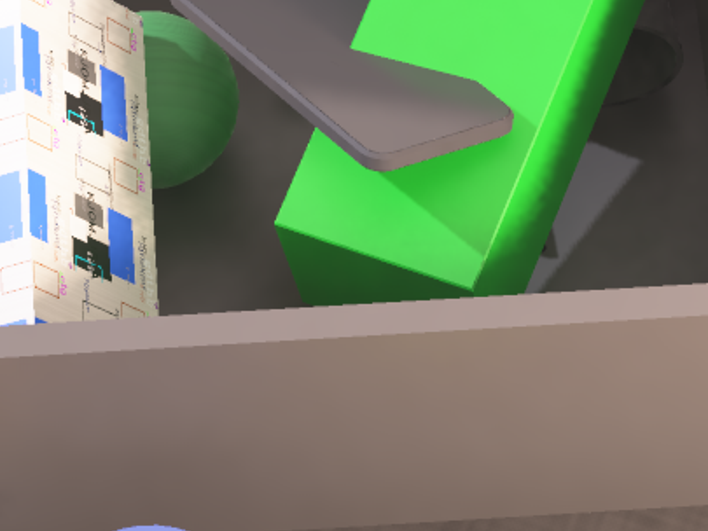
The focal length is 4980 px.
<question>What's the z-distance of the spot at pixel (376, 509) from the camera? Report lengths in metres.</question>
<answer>1.97 meters.</answer>
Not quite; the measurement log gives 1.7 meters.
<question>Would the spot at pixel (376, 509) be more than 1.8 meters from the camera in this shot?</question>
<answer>No.</answer>
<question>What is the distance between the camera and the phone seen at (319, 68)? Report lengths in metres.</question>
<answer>1.64 meters.</answer>
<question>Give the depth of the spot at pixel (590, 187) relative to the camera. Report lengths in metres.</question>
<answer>1.77 meters.</answer>
